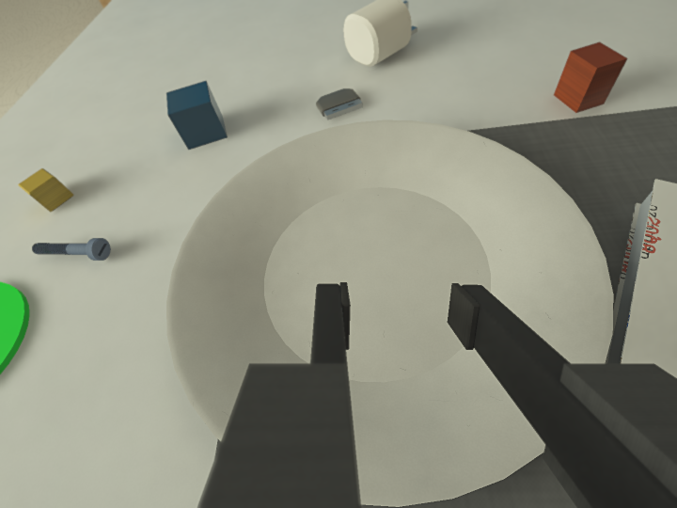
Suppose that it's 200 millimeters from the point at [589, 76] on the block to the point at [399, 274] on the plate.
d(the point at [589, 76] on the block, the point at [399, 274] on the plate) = 200 millimeters.
